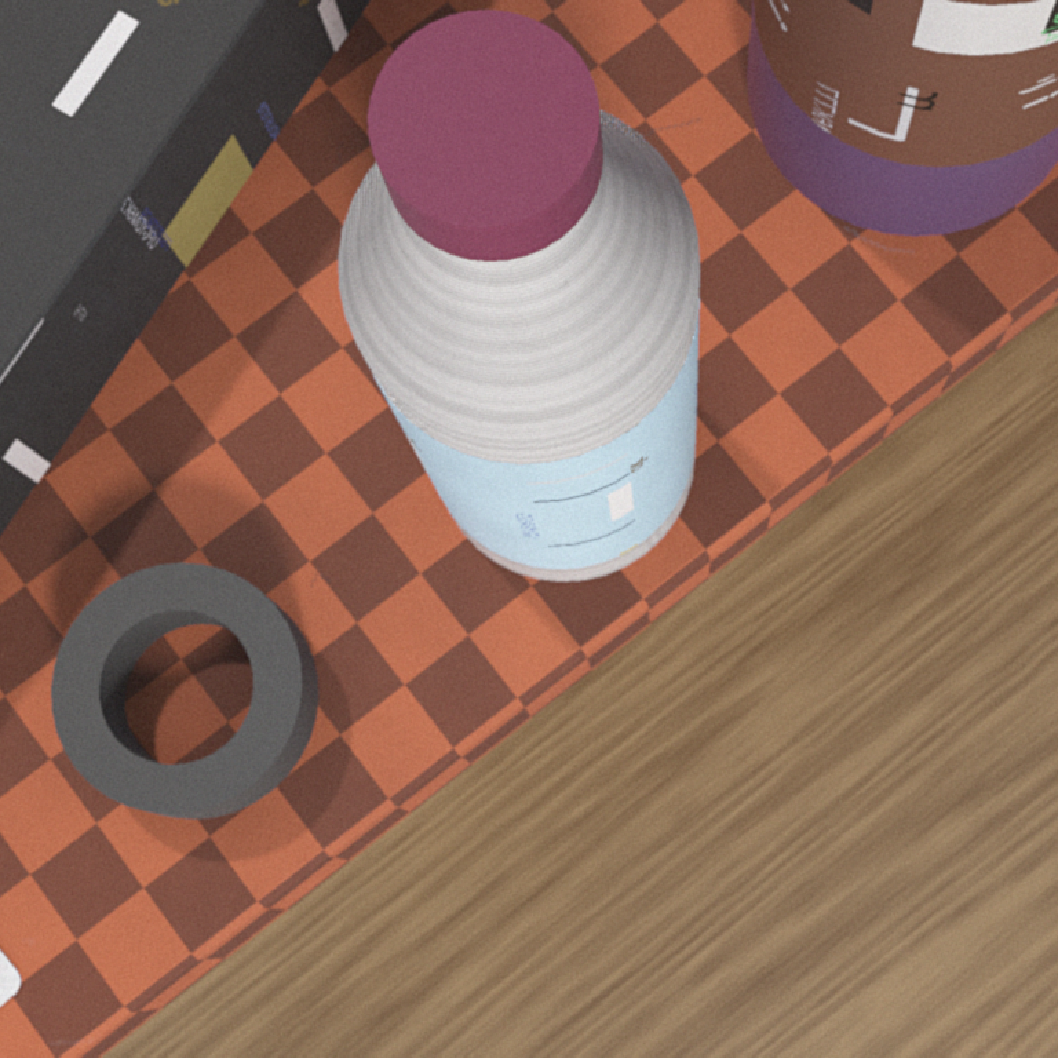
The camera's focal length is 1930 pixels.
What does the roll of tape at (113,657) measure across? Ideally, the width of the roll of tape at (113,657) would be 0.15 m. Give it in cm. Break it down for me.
Depth ≈ 40.0 cm
Endpoints: (91, 601), (275, 785)
Size in the image = √((275 - 91)² + (785 - 601)²) = 260 px
Physical size = depth · size in the image / focal length = 40.0 · 260 / 1930 = 5.4 cm
